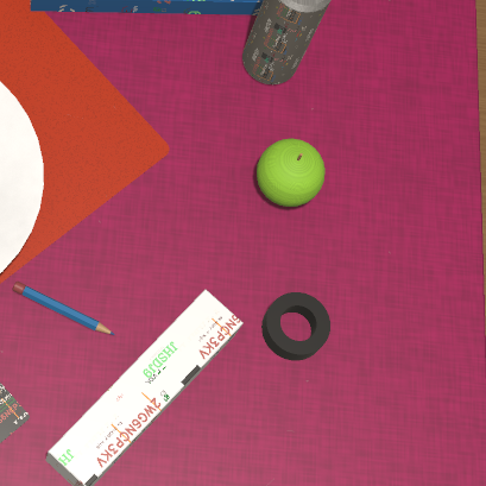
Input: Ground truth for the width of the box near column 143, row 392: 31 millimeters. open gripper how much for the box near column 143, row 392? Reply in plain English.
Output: The box near column 143, row 392 has a width of 31 millimeters.
